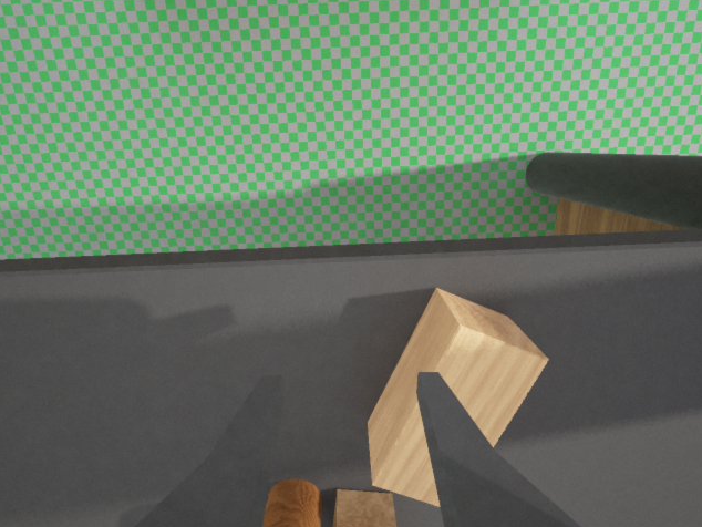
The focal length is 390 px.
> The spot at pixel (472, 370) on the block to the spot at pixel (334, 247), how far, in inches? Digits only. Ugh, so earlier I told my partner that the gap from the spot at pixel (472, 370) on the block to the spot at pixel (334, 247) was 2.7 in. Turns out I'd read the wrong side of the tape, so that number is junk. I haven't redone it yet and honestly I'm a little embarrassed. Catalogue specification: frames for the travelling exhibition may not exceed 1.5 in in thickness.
3.7
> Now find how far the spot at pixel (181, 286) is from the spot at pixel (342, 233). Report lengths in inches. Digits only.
27.4
